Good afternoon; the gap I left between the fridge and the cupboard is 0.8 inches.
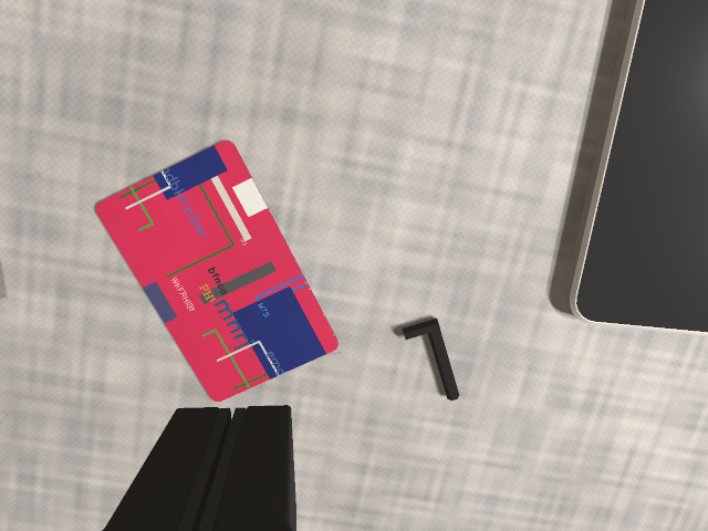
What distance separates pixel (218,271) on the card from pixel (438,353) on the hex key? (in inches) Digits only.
3.4
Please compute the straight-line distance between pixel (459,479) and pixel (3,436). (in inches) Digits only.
7.1
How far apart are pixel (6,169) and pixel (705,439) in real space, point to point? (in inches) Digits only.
11.1
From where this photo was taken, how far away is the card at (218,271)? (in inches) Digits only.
9
